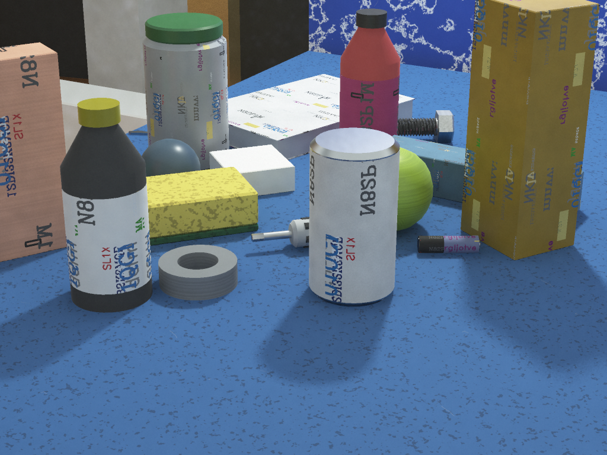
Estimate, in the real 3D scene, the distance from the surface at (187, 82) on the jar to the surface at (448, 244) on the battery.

approx. 12.1 in

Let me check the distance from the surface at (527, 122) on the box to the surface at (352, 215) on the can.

approx. 6.7 in

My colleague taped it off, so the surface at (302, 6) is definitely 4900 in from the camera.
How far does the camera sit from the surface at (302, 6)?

Roughly 162.8 in. The 4900 in figure must have the wrong number or unit.

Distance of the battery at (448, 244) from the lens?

approx. 36.1 in

